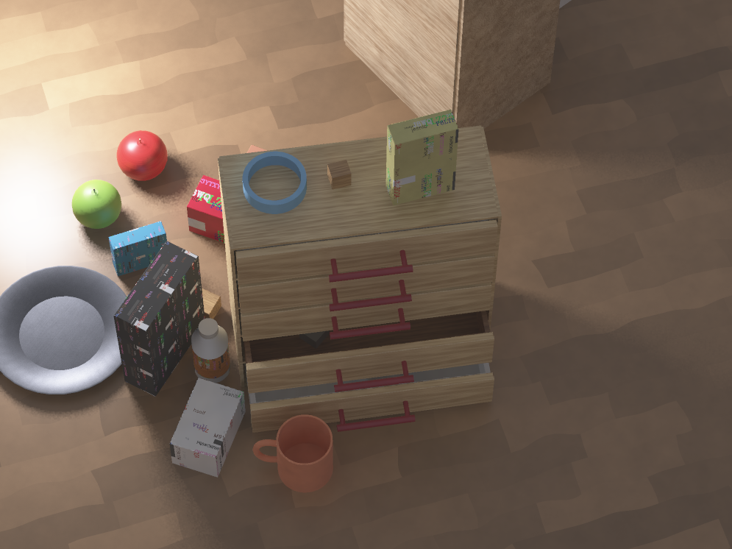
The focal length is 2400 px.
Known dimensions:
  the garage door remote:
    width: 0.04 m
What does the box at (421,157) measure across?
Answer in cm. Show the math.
Distance from the camera ≈ 335.8 cm
Opposite edges: (386, 166), (457, 148)
Size in the image = √((457 − 386)² + (166 − 148)²) = 73 px
True size = distance from the camera × size in the image / focal length = 335.8 × 73 / 2400 = 10.2 cm
